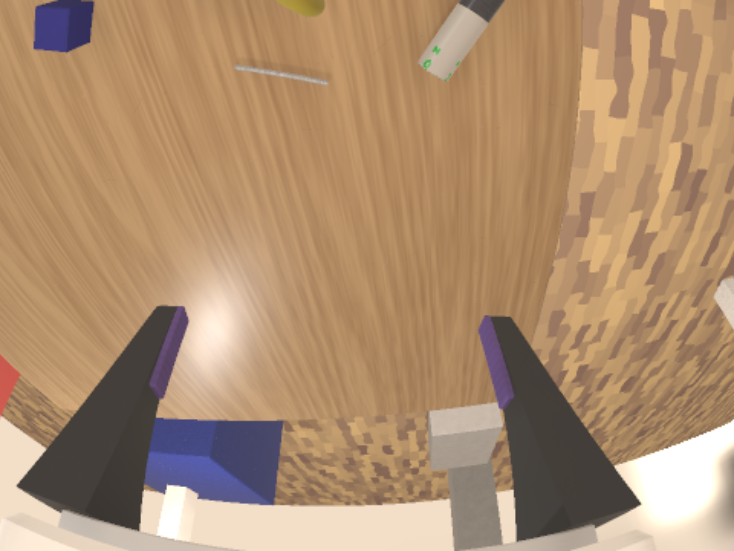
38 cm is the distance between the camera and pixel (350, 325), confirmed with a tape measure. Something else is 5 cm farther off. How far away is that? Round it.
43 cm
